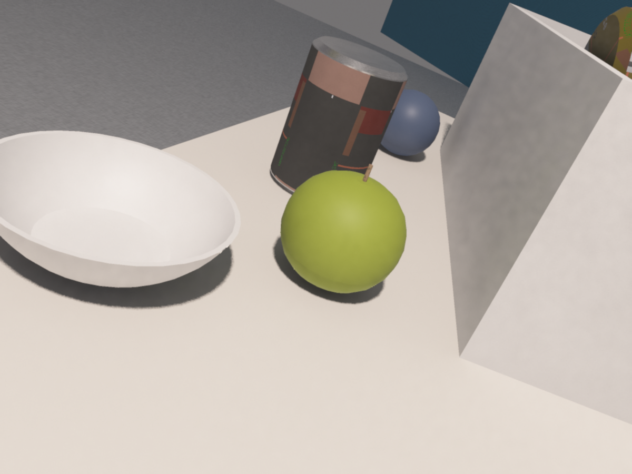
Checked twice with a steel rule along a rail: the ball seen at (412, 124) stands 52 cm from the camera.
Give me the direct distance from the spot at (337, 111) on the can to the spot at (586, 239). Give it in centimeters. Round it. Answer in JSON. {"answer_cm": 17}
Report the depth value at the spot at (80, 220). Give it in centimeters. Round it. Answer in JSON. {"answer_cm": 29}
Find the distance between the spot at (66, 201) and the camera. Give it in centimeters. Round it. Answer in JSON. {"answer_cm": 30}
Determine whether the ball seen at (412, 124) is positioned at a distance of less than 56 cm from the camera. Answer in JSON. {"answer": true}
